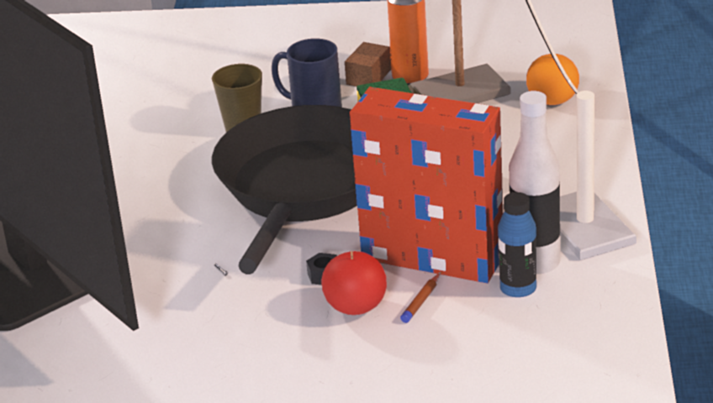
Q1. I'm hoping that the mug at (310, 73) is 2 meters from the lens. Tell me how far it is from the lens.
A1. approx. 2.53 meters

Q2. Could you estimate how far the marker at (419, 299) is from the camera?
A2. approx. 2.22 meters

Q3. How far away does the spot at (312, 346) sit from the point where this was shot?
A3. approx. 2.18 meters

